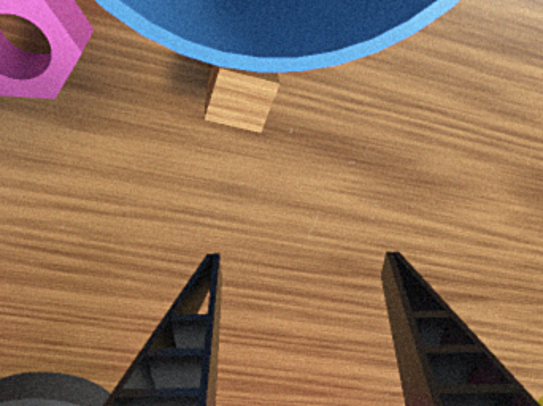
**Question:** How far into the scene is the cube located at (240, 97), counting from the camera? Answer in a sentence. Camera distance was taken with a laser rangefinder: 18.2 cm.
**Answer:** You said it's 18.2 cm.

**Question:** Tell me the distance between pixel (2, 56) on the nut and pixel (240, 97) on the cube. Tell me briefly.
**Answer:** 8.7 cm

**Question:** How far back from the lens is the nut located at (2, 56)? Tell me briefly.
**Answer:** Depth: 17.6 cm.

